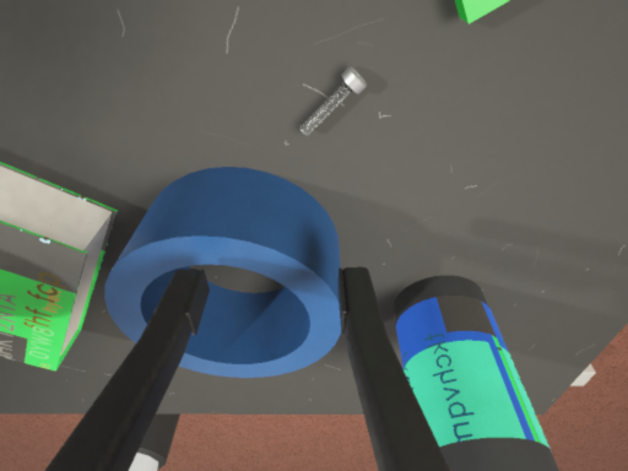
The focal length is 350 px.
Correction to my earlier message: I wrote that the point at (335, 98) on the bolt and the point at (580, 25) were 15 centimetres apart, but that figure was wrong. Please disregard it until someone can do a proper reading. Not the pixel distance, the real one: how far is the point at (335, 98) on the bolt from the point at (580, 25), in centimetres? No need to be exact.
9 centimetres
